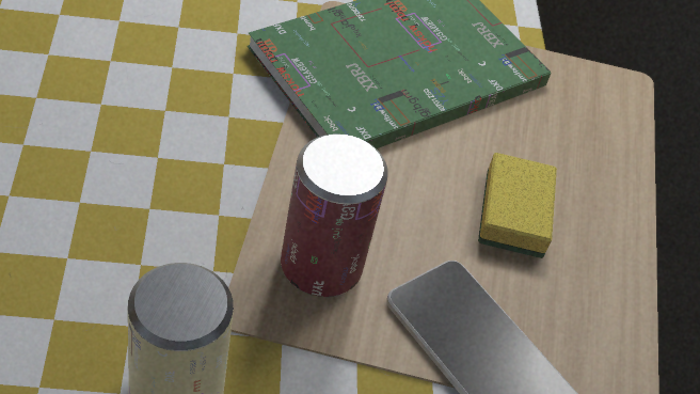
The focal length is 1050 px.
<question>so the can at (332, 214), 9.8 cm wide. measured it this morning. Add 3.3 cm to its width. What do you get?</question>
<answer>13.1 cm</answer>
